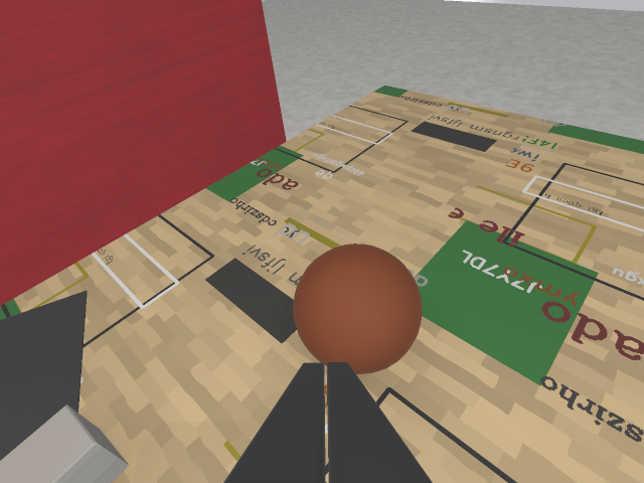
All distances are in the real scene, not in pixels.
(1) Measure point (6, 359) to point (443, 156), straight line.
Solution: 37.2 cm
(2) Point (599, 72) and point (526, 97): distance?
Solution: 56.1 cm
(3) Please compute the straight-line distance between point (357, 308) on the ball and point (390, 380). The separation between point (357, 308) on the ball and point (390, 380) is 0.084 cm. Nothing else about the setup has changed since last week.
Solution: About 6.2 cm, going by the photo. Is 0.084 cm a typo?
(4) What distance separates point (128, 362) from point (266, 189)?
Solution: 18.3 cm
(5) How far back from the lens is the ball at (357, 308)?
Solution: 16 cm
